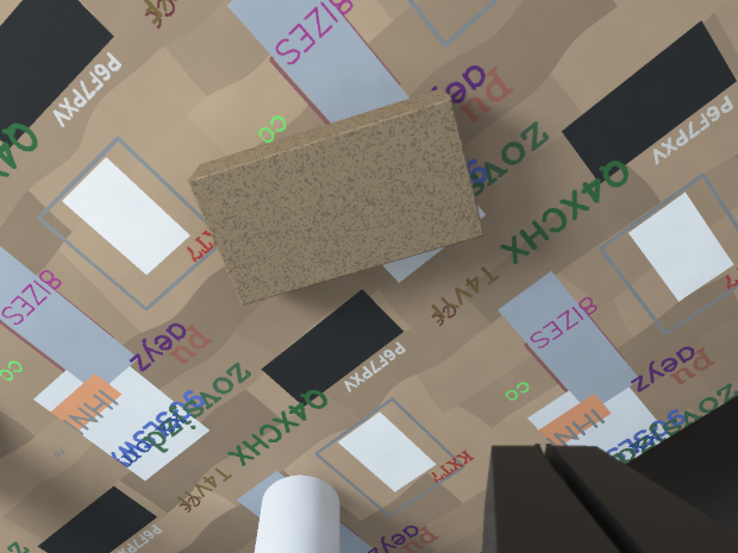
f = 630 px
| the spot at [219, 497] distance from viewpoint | 442mm |
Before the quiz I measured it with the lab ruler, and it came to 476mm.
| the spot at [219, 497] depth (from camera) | 476mm |
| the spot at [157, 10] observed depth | 332mm |
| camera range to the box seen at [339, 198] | 343mm |
